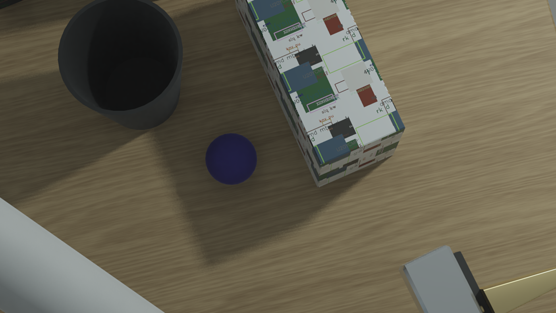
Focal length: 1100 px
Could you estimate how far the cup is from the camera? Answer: Depth: 878 mm.
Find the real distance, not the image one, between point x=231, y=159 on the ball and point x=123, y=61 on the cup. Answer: Roughly 128 mm.
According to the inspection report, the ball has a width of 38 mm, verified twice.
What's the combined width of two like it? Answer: That would be 76 mm.
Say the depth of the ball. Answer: The depth is 814 mm.
